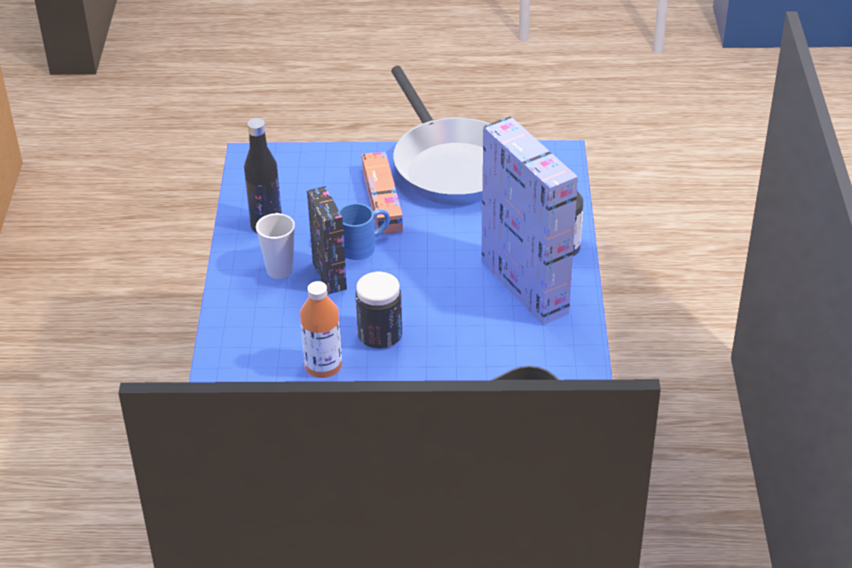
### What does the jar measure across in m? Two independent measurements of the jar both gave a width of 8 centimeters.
0.08

